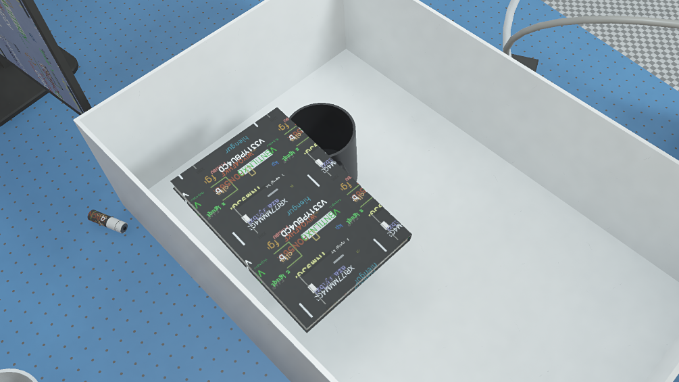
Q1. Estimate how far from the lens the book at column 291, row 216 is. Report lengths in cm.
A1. Looks like 69.5 cm.

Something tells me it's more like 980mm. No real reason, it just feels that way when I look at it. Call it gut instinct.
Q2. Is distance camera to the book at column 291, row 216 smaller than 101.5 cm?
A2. Yes.

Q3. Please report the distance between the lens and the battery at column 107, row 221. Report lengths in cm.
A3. Roughly 82.1 cm from the viewpoint.

